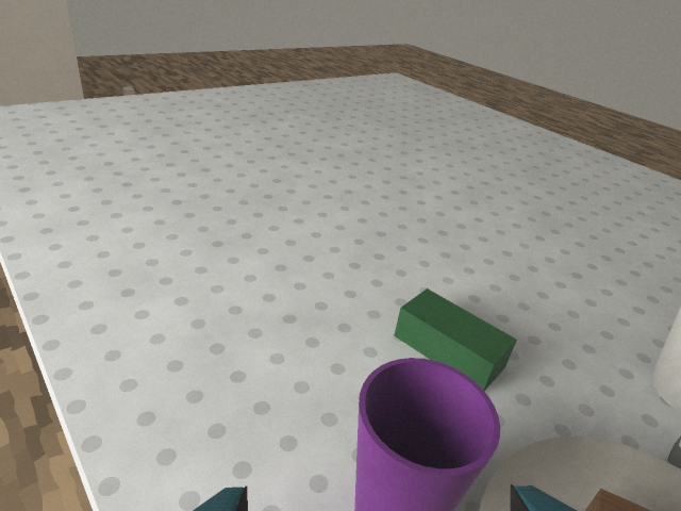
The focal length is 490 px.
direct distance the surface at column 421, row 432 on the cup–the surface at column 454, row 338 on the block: 0.114 m
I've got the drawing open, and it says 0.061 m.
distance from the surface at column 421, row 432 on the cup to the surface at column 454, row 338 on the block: 0.061 m
